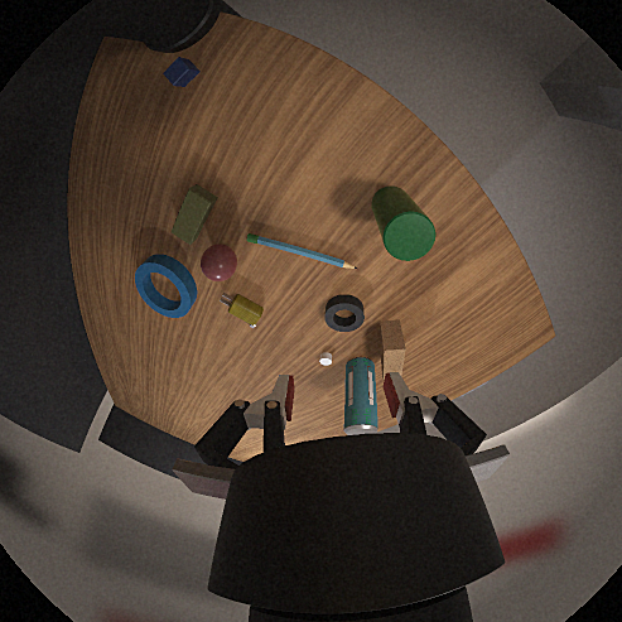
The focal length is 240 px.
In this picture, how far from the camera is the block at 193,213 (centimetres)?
24.6

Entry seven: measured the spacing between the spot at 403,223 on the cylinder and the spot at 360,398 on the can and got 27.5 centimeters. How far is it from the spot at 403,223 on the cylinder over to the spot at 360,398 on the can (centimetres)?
27.5

